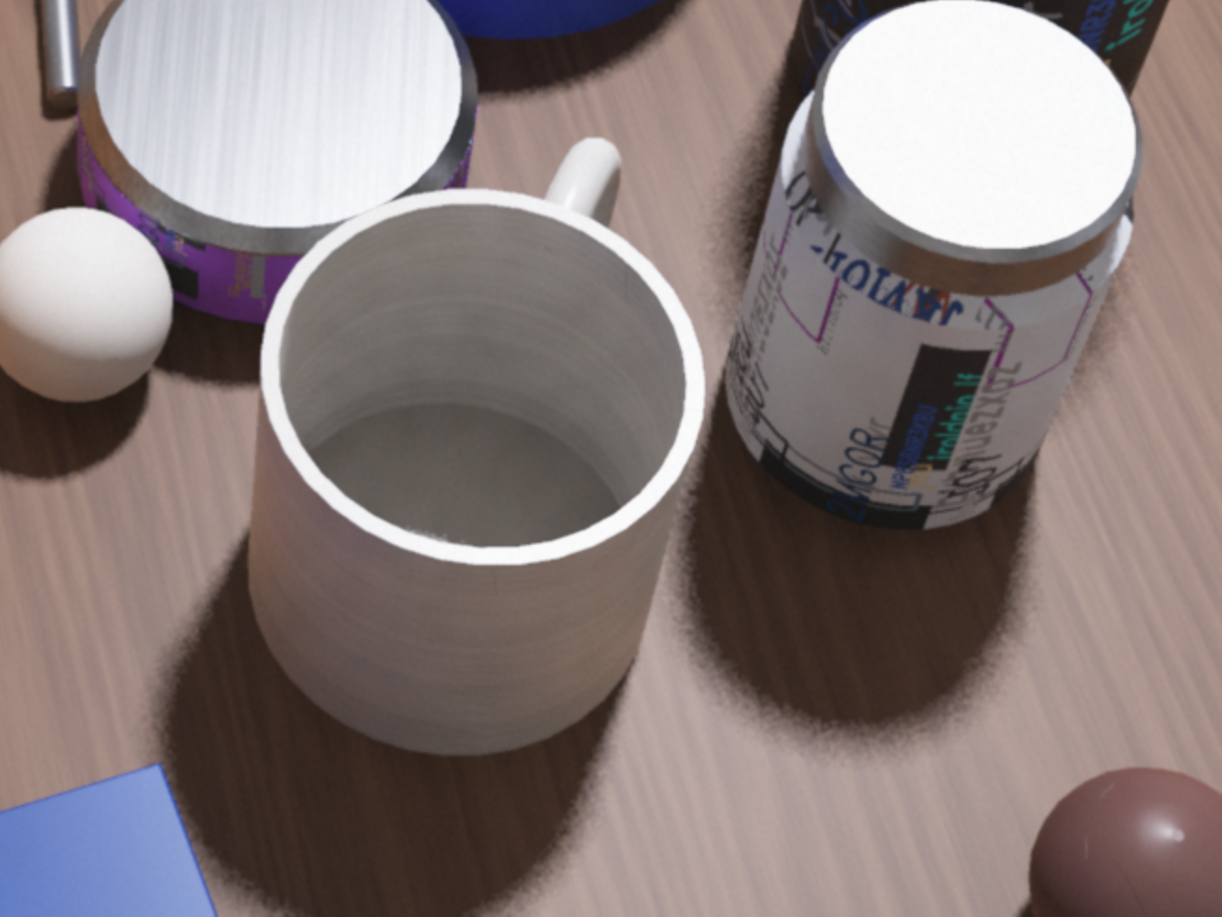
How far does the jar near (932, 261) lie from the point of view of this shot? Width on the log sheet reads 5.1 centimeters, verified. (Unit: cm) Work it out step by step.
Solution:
Actual size ~ 5.1 cm (given)
Opposite edges: (771, 196), (1090, 330)
Size in the image = sqrt((1090 - 771)**2 + (330 - 196)**2) = 346 px
Focal length ~ 3450 px
Distance = focal length * actual size / size in the image = 3450 * 5.1 / 346 = 50.9 cm
